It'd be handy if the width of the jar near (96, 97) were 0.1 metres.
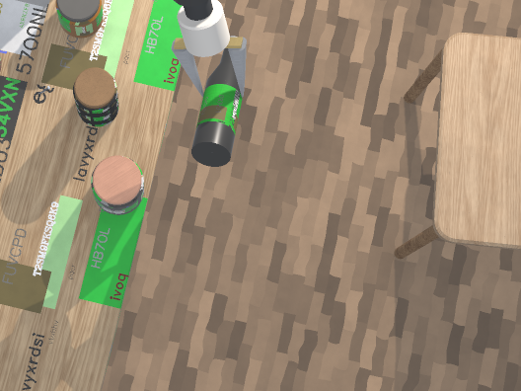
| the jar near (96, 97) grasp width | 0.07 metres |
